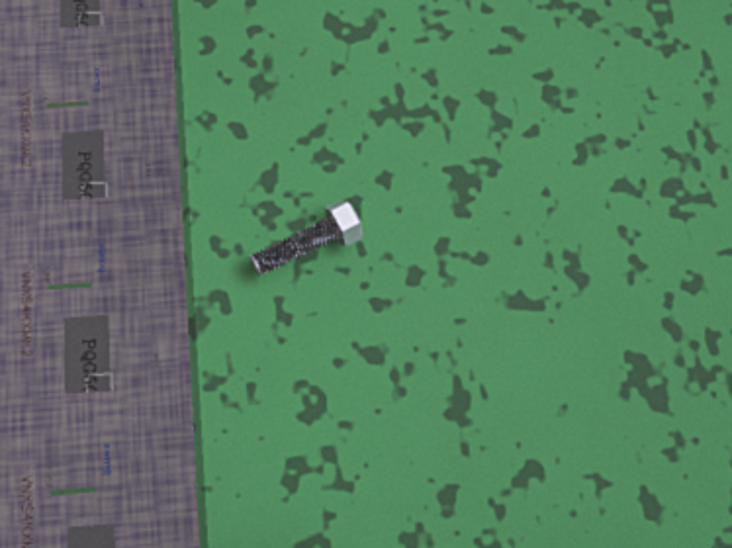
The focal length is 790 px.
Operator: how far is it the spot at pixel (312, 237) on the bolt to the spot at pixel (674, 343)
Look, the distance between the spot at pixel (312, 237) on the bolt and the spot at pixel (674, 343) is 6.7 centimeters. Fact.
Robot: From the spot at pixel (312, 237) on the bolt to the spot at pixel (674, 343) it is 6.7 centimeters.
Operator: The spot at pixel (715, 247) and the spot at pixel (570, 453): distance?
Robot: As the crow flies, the spot at pixel (715, 247) to the spot at pixel (570, 453) is 4.8 centimeters.
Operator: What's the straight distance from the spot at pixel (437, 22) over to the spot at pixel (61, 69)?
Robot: The straight-line distance between the spot at pixel (437, 22) and the spot at pixel (61, 69) is 58.3 centimeters.
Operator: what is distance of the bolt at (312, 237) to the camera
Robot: The depth of the bolt at (312, 237) is 13.7 centimeters.
